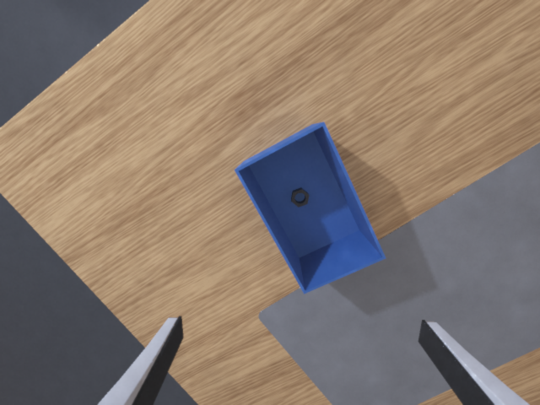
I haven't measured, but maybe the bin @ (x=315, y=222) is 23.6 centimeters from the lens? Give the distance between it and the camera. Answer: 26.6 centimeters.
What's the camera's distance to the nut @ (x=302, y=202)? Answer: 25.5 centimeters.
